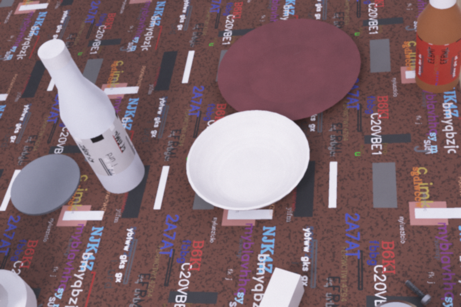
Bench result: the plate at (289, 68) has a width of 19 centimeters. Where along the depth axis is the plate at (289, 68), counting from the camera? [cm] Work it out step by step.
Physical span ≈ 19.0 cm, as given
Endpoints: (223, 57), (356, 78)
Span in pixels = √((356 - 223)² + (78 - 57)²) = 135 px
Focal length ≈ 630 px
Depth = focal length × physical span / span in pixels = 630 × 19.0 / 135 = 88.7 cm
